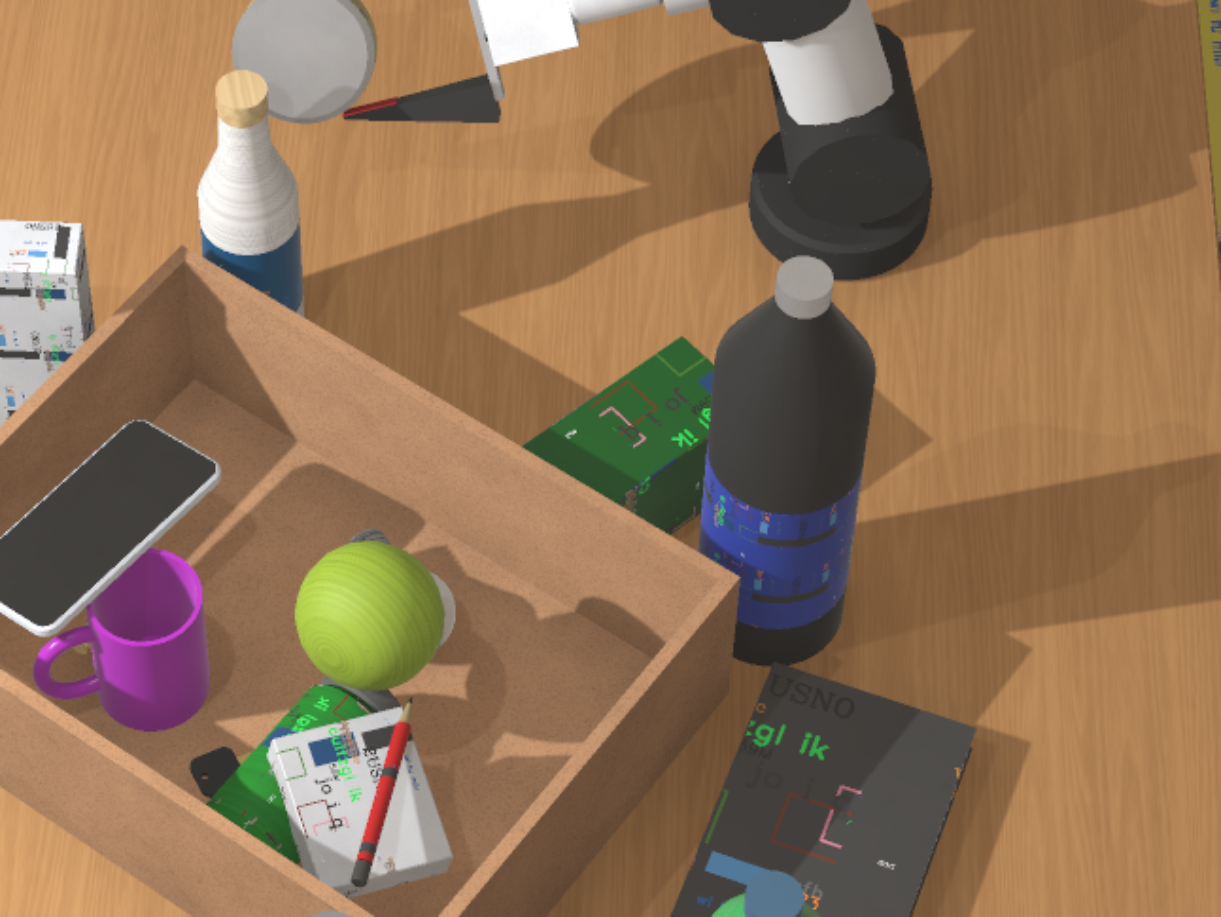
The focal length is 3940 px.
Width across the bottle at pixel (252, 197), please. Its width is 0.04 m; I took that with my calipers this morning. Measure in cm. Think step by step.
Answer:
Real size ≈ 4.0 cm (given)
So the width is 4.0 cm.
